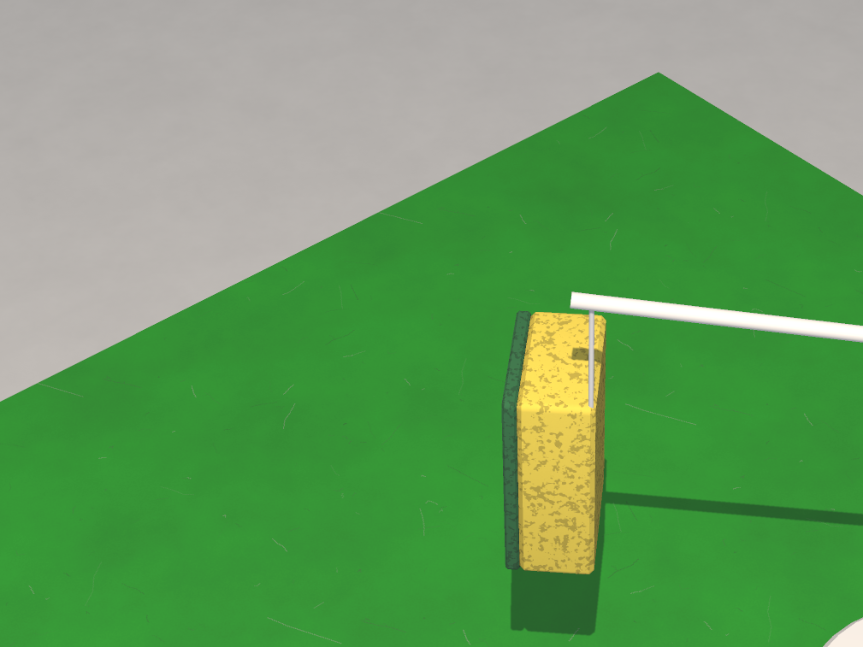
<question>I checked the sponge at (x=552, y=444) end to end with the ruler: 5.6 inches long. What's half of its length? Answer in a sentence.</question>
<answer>Going by the figure you gave, it's 2.8 inches.</answer>
